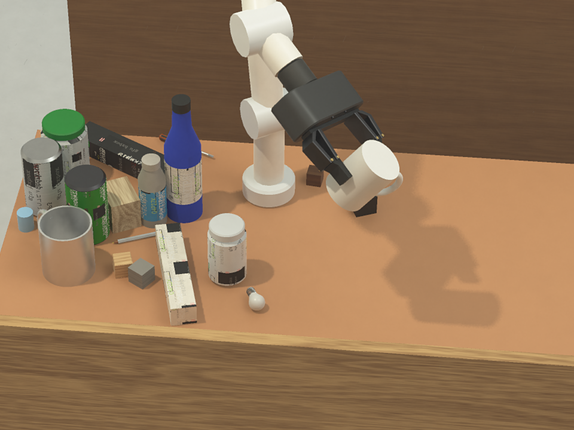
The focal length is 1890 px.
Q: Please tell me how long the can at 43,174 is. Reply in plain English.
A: Along its longest axis, the can at 43,174 measures 0.12 m.
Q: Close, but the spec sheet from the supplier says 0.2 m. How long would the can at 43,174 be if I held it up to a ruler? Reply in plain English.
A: The true length of the can at 43,174, not its pixel size, is 0.2 m.
